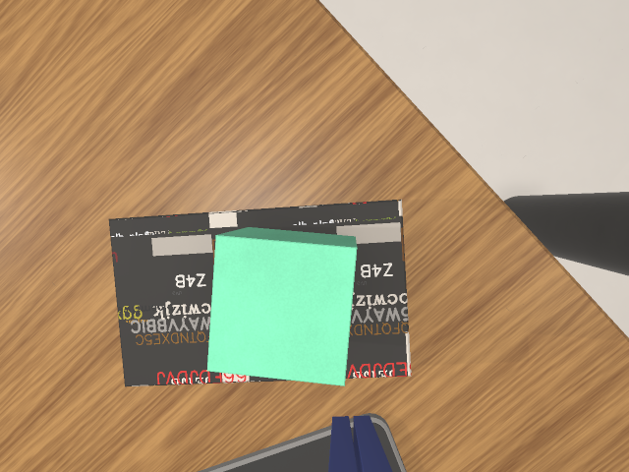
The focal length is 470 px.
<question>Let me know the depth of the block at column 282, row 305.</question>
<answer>16.4cm</answer>
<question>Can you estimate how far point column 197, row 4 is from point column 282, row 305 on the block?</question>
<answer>18.2cm</answer>
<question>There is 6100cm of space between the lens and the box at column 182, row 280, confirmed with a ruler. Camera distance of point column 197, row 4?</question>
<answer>25.3cm</answer>
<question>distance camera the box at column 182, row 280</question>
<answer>I think there's been a mix-up: it looks like 22.2cm, not 6100cm.</answer>
